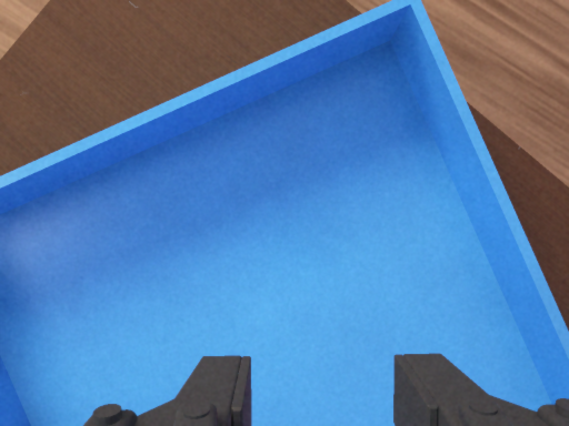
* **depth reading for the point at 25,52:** 27.1cm
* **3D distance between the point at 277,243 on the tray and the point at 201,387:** 17.6cm
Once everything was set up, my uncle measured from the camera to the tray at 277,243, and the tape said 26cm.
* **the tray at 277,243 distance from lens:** 26cm
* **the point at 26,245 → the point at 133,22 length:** 14.7cm
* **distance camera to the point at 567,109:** 26cm
